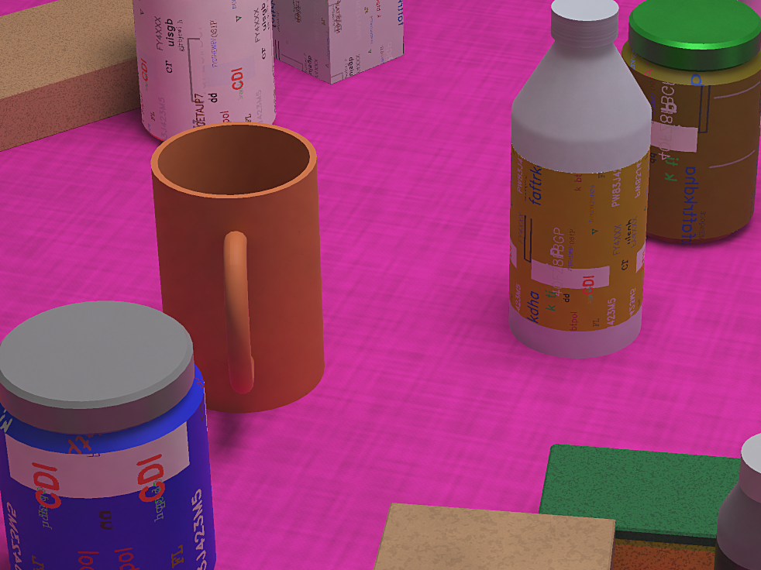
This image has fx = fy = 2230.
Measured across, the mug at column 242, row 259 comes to 0.071 metres.
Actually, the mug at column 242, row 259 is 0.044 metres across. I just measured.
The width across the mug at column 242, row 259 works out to 0.044 metres.
